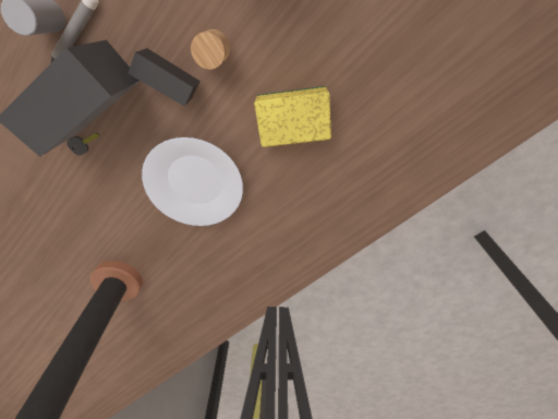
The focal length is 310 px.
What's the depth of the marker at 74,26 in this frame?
36.1 cm
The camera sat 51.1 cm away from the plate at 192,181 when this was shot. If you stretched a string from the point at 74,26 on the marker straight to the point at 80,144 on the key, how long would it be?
16.6 cm
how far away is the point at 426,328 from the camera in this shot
222.5 cm
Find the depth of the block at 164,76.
39 cm
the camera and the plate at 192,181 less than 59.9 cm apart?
yes
